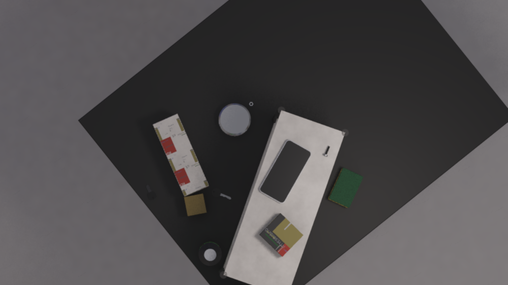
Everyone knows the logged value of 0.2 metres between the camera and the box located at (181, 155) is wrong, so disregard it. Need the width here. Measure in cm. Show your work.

Distance from the camera ≈ 356.8 cm
Edges: (168, 160), (192, 150)
Span in the image = sqrt((192 - 168)^2 + (160 - 150)^2) = 26 px
Focal length ≈ 1360 px
Physical span = distance from the camera * span in the image / focal length = 356.8 * 26 / 1360 = 6.8 cm
